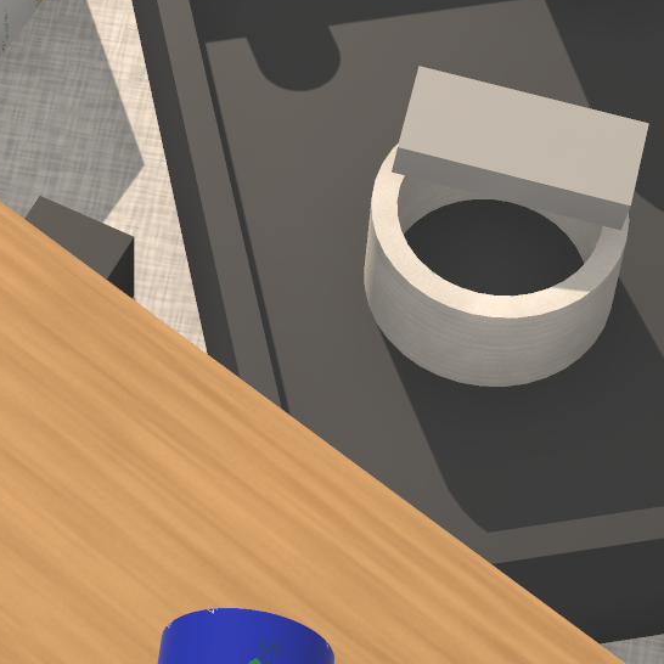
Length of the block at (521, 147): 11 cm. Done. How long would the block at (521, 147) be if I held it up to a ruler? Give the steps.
Actual size ~ 11.0 cm (your figure)
So the length is 11.0 cm.
